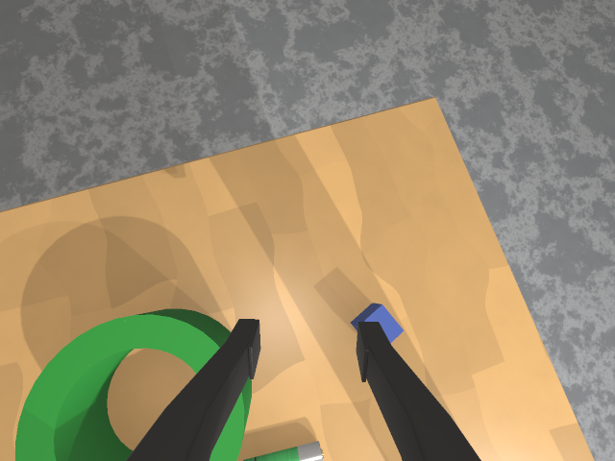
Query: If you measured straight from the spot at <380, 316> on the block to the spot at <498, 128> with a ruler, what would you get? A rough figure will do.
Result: 1.28 metres
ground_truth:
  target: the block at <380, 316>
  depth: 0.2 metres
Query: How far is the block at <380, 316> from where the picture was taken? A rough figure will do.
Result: 0.2 metres
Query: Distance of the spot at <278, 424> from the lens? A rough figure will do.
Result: 0.2 metres
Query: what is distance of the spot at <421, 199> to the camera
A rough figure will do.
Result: 0.24 metres
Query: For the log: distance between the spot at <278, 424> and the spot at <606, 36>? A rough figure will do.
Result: 1.96 metres
